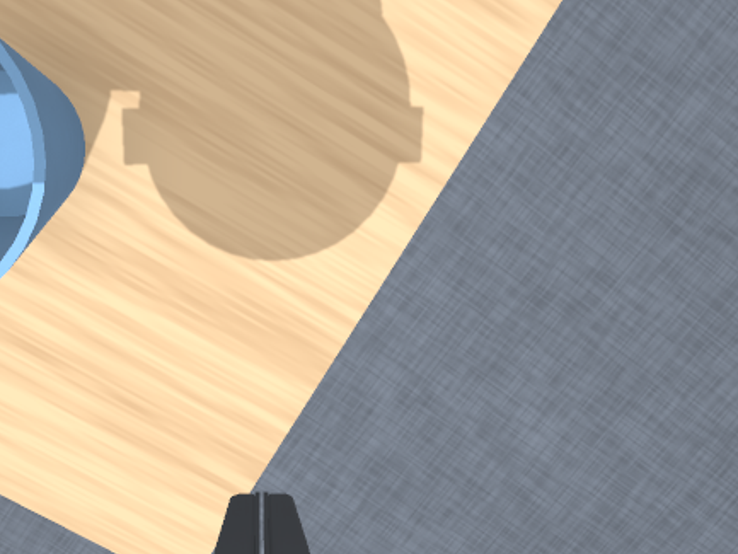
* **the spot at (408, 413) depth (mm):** 331
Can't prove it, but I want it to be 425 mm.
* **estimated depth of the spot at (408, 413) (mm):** 331
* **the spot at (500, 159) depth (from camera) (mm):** 315
